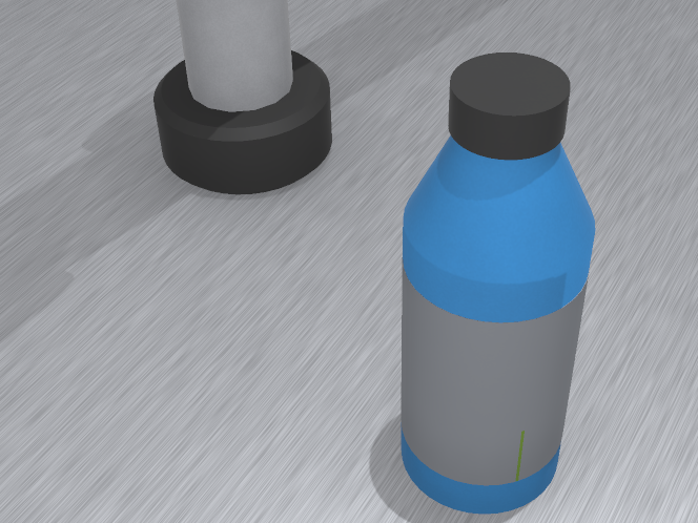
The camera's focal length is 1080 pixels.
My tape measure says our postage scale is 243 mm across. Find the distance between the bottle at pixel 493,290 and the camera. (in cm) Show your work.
Real size ≈ 5.0 cm
Opposite edges: (402, 281), (586, 284)
Apparent size = √((586 − 402)² + (284 − 281)²) = 184 px
Depth = focal length × real size ÷ apparent size = 1080 × 5.0 ÷ 184 = 29.3 cm
